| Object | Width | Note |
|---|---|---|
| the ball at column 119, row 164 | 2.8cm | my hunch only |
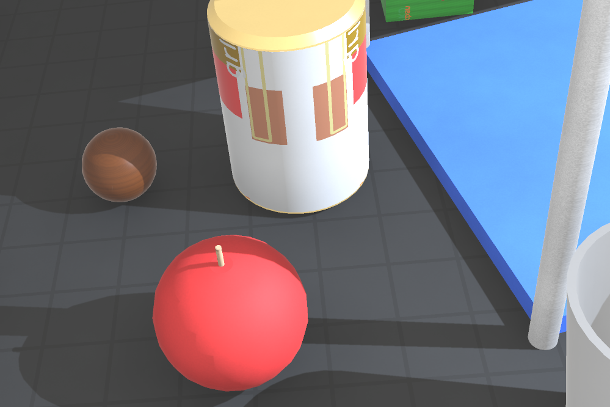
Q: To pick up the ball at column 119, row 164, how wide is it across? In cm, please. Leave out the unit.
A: 3.8
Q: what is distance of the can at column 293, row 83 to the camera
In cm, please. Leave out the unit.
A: 40.4
